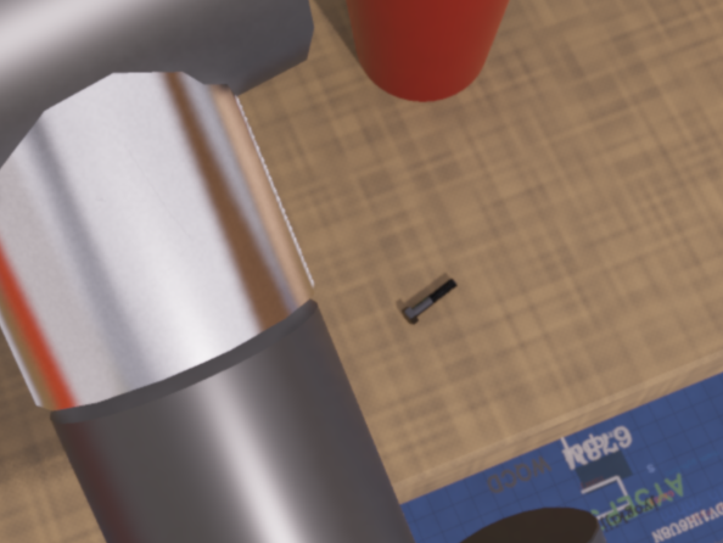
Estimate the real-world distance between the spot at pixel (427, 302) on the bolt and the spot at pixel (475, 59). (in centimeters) 9.3
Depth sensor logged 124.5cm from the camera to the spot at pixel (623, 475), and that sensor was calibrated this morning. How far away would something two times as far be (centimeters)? 249
